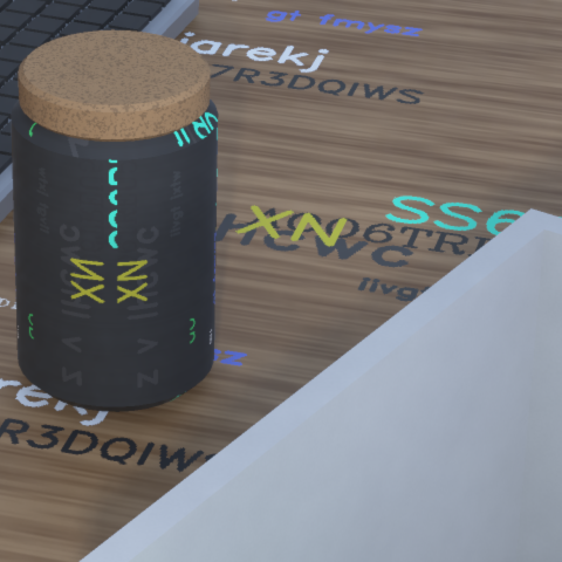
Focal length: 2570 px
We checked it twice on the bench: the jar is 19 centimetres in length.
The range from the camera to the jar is 123.5 centimetres.
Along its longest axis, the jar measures 19 centimetres.
